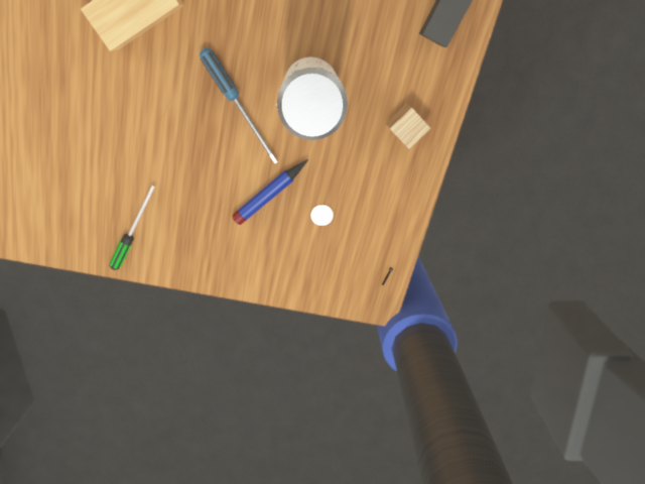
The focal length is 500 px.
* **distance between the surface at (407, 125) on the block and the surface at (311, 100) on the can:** 14.6cm
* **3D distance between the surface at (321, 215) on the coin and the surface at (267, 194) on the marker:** 6.5cm
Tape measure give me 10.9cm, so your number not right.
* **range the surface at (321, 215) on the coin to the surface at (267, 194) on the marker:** 10.9cm
